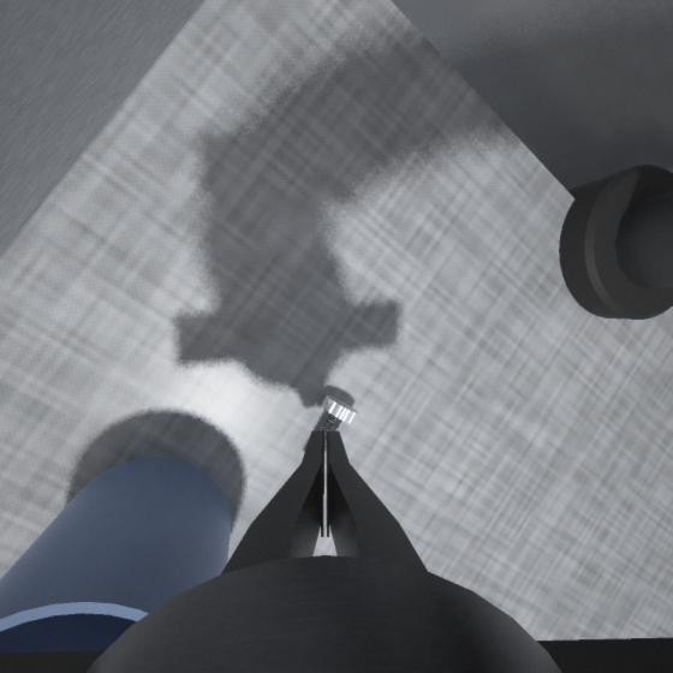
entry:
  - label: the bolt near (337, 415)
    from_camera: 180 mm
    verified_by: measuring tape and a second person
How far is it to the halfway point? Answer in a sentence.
Going by the figure you gave, it's 90 mm.
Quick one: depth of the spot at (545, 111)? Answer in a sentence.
The depth is 267 mm.
